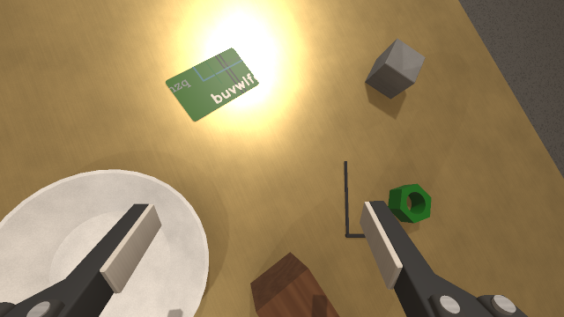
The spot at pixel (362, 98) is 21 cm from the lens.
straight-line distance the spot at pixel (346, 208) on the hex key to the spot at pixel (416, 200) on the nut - 6.5 cm
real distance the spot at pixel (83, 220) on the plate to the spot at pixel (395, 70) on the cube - 25.5 cm
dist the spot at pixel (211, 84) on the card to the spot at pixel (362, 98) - 13.7 cm
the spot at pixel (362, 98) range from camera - 21 cm
